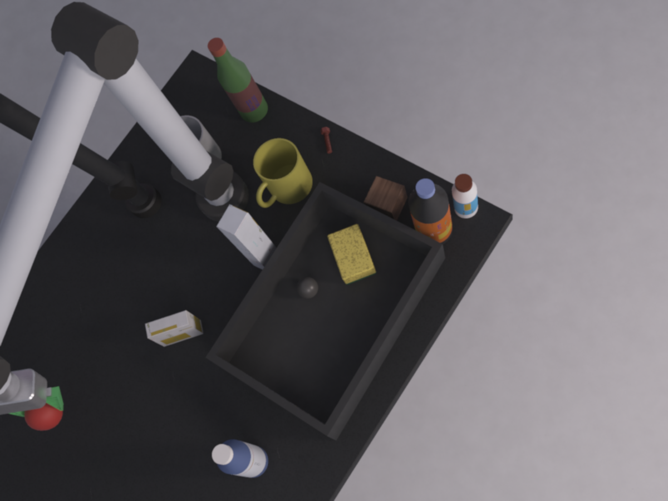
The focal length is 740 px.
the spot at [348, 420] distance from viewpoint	129.1 cm.
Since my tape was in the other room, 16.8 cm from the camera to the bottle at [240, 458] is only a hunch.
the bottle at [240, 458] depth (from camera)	117.6 cm.
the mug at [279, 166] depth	147.3 cm.
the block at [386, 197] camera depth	135.5 cm.
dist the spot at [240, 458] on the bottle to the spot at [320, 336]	27.5 cm.
